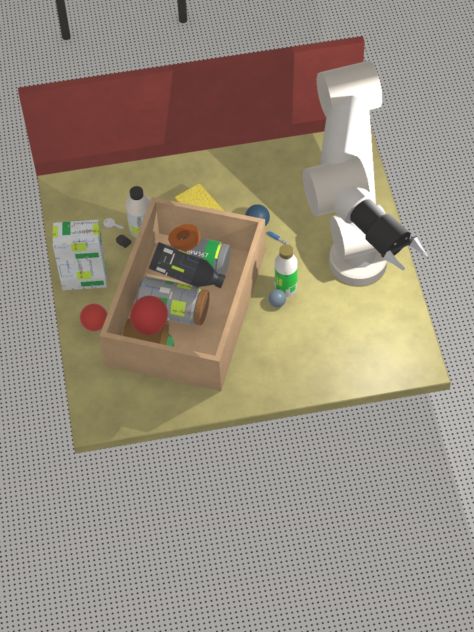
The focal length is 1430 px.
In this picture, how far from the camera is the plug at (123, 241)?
3.25m

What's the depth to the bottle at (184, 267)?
3.06m

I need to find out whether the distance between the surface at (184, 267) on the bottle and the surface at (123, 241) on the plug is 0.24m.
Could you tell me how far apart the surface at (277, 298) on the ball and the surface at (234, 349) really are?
0.15m

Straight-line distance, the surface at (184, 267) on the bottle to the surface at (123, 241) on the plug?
0.25m

